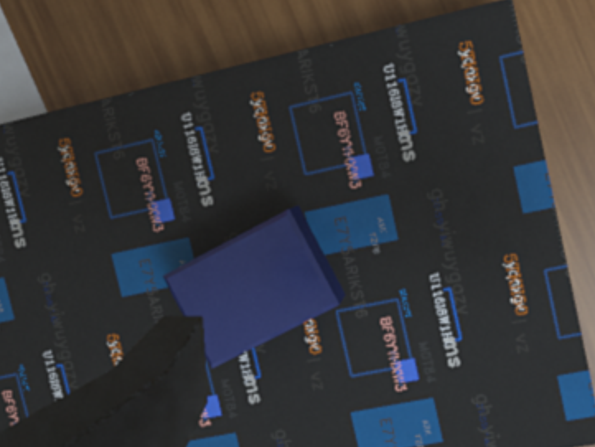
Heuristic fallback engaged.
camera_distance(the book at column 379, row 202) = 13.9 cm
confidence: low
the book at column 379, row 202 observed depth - 21.9 cm.
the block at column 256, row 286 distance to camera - 21.3 cm.
